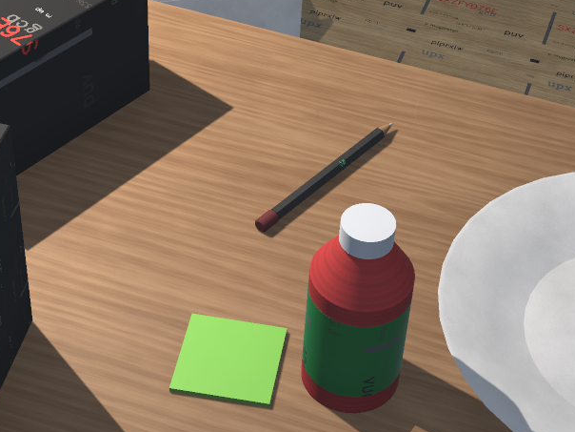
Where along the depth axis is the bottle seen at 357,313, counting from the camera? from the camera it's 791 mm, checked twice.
791 mm
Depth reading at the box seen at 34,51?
942 mm
